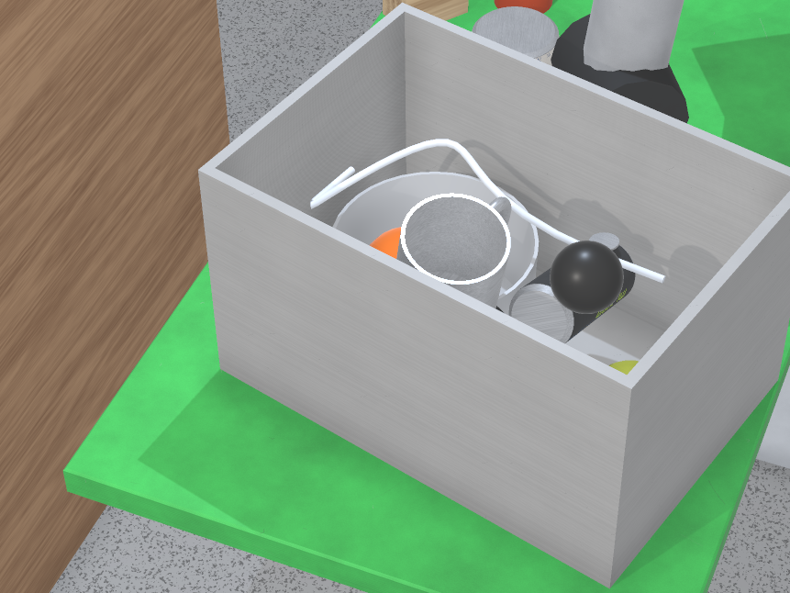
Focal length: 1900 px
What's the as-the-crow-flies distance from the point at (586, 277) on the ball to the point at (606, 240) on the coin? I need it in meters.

0.14

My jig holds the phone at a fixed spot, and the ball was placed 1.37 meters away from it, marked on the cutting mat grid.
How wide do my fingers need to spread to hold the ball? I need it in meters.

0.05

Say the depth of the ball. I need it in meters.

1.37

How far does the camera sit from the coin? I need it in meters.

1.5

